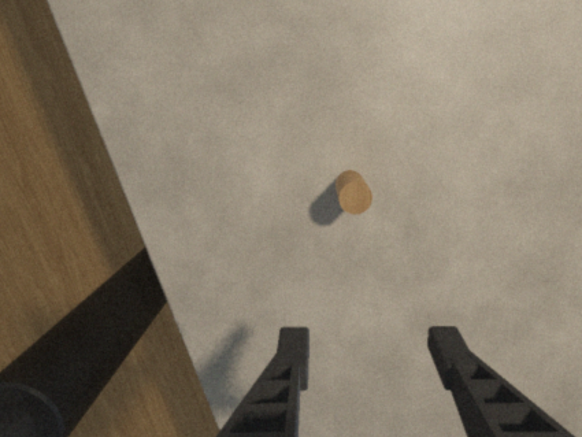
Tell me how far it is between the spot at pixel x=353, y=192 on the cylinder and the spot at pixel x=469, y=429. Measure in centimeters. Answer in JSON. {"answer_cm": 23.5}
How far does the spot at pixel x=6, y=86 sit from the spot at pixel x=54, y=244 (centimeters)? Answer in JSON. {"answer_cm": 33.1}
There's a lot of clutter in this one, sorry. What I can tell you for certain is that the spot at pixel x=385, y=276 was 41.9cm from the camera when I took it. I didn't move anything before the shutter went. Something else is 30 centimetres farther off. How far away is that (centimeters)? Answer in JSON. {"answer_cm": 71.9}
